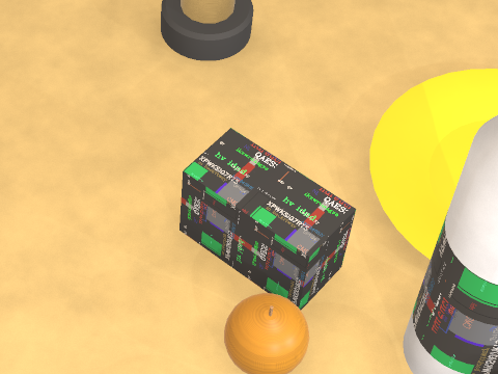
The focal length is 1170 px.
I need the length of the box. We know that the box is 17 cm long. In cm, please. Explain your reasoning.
Actual size ~ 17.0 cm (as stated)
So the length is 17.0 cm.
